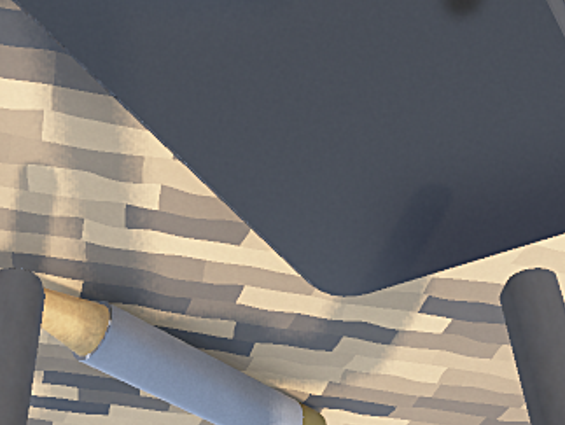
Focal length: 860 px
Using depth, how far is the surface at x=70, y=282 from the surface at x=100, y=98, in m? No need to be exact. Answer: ~0.07 meters
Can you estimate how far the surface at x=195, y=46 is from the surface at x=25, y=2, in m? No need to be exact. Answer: ~0.03 meters
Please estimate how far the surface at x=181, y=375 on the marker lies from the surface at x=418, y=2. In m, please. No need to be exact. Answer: ~0.13 meters
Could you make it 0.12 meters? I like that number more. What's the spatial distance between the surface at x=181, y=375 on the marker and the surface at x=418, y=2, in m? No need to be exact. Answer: ~0.13 meters
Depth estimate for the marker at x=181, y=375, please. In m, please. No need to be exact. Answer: ~0.22 meters
